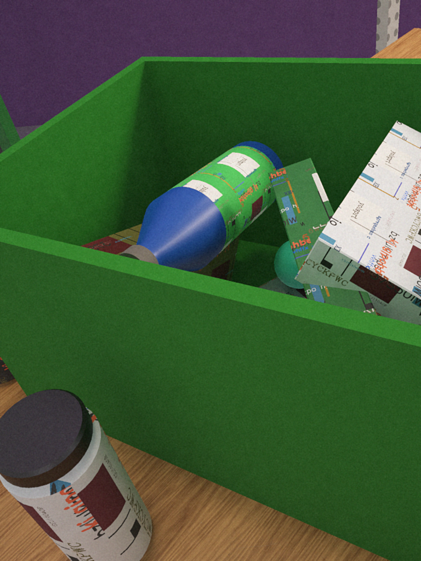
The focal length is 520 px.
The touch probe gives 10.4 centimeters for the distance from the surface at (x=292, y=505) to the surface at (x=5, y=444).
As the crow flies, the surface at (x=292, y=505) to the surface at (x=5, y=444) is 10.4 centimeters.
